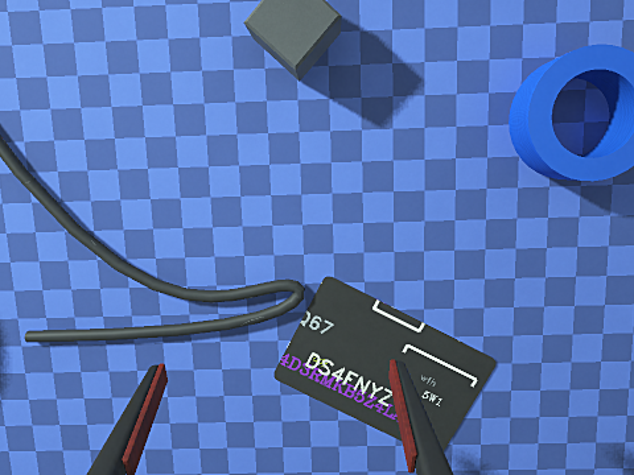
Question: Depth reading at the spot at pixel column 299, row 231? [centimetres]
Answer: approx. 20.3 centimetres

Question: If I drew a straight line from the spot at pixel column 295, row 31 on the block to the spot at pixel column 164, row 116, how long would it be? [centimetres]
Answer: approx. 6.7 centimetres

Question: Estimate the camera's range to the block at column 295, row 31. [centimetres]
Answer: approx. 16.7 centimetres

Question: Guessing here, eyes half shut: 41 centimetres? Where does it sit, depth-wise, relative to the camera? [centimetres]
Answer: approx. 16.7 centimetres

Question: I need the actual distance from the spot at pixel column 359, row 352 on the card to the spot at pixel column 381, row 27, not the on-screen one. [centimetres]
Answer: approx. 13.8 centimetres

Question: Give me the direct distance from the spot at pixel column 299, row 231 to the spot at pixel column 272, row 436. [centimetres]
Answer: approx. 9.7 centimetres

